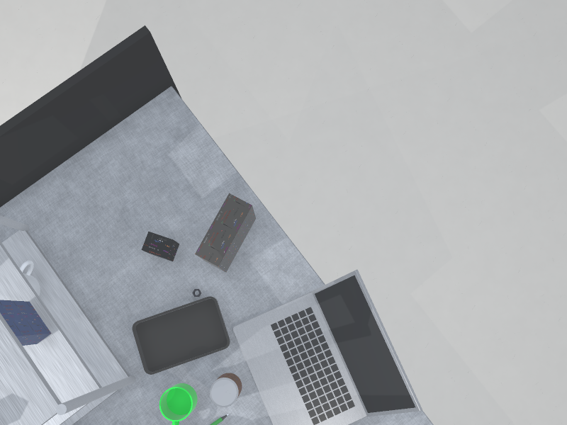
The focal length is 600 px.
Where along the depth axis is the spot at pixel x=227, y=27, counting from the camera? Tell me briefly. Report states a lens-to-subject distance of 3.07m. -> From what you told me, 3.07m.
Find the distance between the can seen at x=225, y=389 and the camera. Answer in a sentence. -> The camera is 1.82m from the can seen at x=225, y=389.
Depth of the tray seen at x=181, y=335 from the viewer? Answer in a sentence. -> The camera is 2.01m from the tray seen at x=181, y=335.
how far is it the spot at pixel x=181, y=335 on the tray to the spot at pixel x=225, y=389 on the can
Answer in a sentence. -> I get 0.28m.
